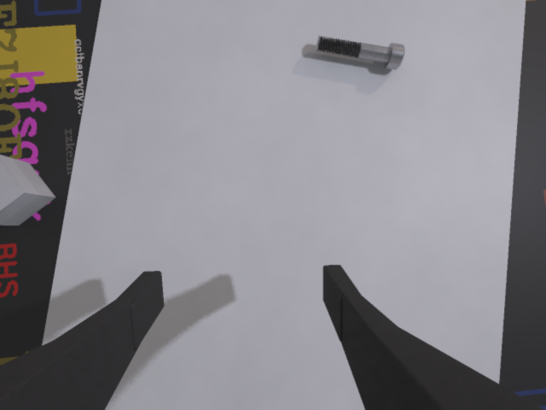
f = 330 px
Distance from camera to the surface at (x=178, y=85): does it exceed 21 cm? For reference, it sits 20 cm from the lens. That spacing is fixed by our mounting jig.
No.

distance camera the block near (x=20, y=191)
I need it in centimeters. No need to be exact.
Around 17 cm.

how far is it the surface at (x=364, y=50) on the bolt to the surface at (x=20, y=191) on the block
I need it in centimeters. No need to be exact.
Around 20 cm.

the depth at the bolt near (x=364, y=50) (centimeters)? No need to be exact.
Around 19 cm.

